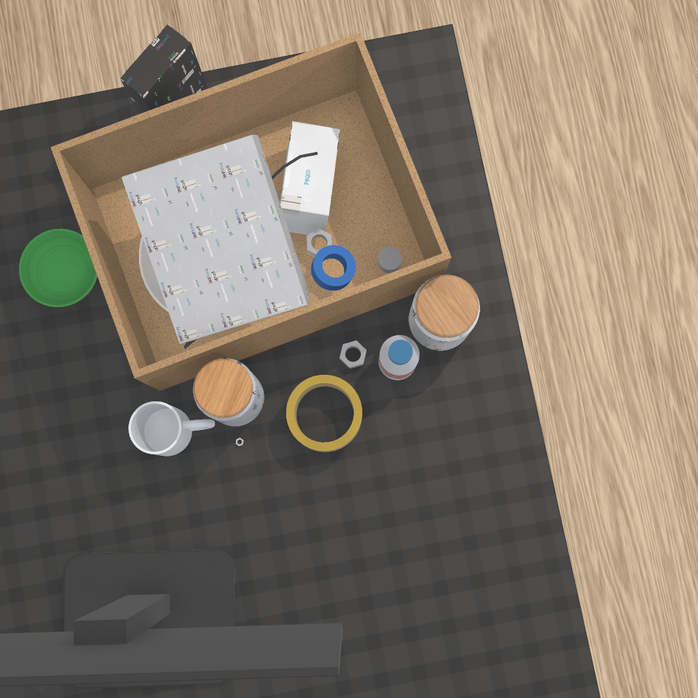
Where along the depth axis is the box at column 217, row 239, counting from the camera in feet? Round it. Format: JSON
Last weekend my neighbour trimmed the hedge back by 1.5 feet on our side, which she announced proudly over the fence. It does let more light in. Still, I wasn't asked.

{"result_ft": 4}

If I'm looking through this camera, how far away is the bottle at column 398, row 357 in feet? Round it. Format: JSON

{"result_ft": 4}

